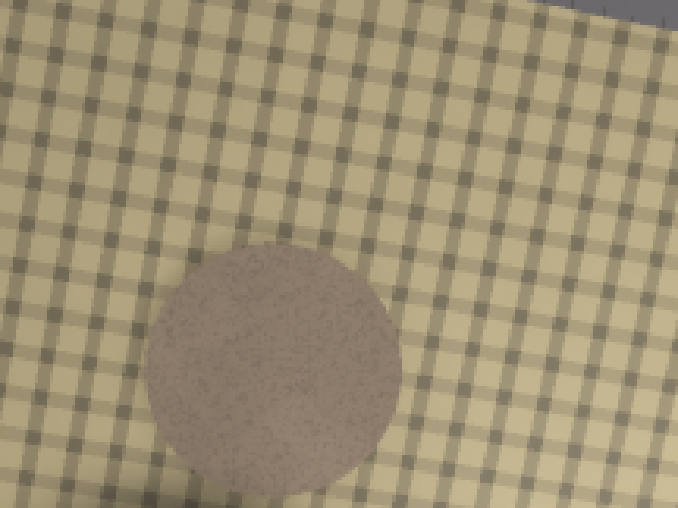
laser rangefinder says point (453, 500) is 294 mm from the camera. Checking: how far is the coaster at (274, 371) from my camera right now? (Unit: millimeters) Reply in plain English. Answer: The camera is 285 mm from the coaster at (274, 371).
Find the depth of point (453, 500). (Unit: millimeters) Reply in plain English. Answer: 294 mm, as you mentioned.
